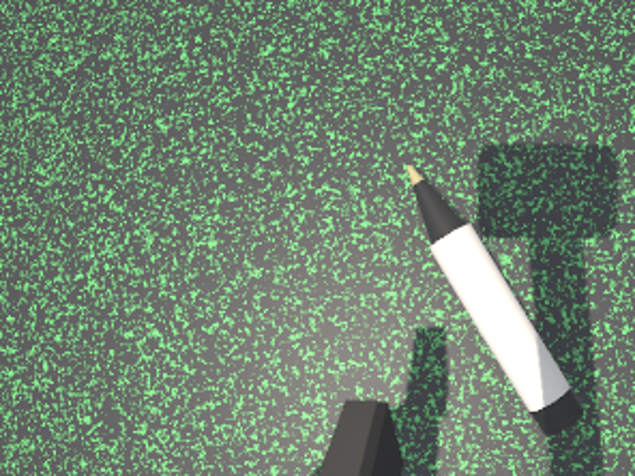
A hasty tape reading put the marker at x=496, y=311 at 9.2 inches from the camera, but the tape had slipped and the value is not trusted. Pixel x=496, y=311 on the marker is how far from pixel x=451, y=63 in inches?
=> Approx. 4.3 inches
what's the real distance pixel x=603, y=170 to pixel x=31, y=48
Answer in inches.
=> Approx. 11.2 inches
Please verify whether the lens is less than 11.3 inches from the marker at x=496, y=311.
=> Yes
